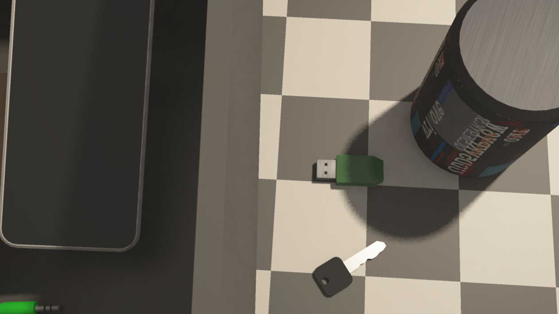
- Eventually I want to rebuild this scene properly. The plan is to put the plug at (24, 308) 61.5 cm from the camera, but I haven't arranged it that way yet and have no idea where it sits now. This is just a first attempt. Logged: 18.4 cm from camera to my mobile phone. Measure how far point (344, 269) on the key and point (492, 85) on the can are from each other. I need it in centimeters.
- Roughly 14.3 cm in a straight line.
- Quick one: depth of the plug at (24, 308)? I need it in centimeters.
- Somewhere near 37.9 cm.
